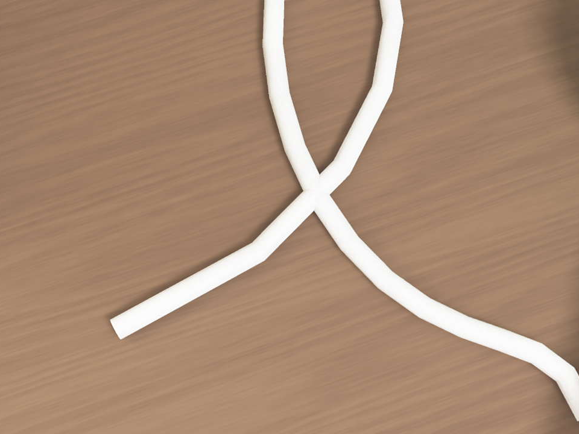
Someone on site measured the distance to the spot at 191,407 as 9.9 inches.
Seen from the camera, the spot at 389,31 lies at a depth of 11 inches.
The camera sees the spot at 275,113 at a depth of 10.8 inches.
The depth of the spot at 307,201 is 10.4 inches.
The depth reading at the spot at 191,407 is 9.9 inches.
